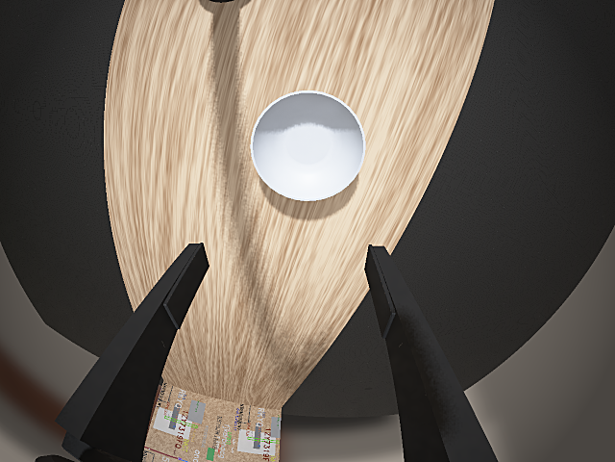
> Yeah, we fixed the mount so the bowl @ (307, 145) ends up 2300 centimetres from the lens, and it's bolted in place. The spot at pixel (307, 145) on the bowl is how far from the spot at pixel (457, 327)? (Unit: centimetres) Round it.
260 centimetres.
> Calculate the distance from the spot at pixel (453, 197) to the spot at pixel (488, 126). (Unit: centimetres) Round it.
51 centimetres.
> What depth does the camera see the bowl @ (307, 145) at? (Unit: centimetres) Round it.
About 33 centimetres, going by the photo. Is 2300 centimetres a typo?
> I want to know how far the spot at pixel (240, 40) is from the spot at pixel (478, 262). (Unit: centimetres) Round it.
203 centimetres.
